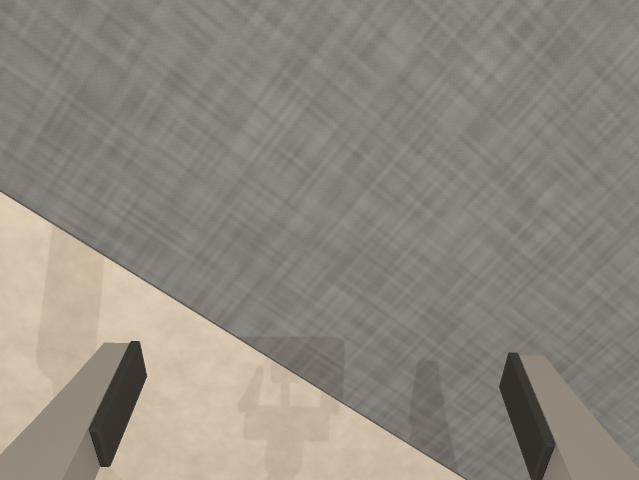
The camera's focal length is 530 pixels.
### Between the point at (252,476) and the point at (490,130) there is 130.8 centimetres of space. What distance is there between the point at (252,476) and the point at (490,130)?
130.8 centimetres

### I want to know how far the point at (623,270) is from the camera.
About 21.1 centimetres

